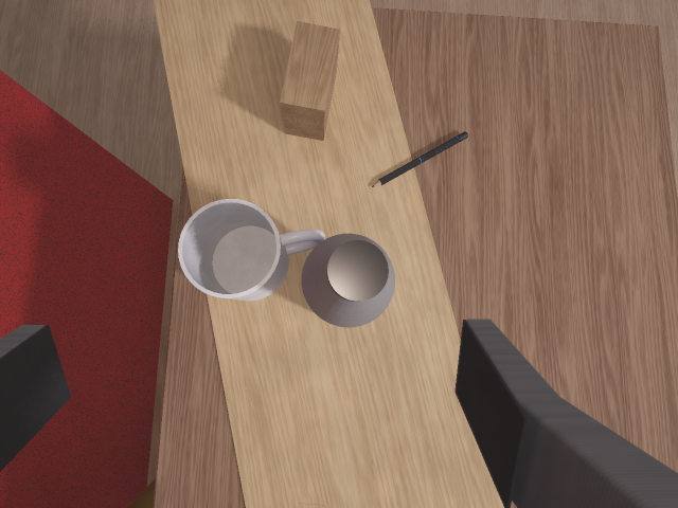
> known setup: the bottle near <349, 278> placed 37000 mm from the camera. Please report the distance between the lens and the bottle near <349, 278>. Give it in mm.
I think there's been a mix-up: it looks like 183 mm, not 37000 mm.
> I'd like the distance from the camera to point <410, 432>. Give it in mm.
About 356 mm.
